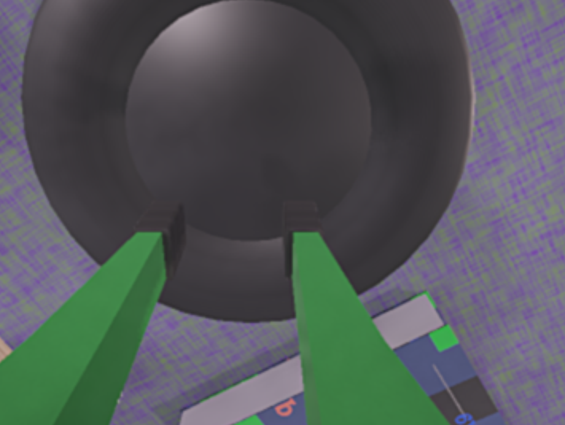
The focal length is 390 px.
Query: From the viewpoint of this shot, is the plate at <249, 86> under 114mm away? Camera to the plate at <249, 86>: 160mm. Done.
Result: No
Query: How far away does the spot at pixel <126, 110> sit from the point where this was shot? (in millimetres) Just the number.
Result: 162
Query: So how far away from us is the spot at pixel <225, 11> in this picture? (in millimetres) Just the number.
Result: 147
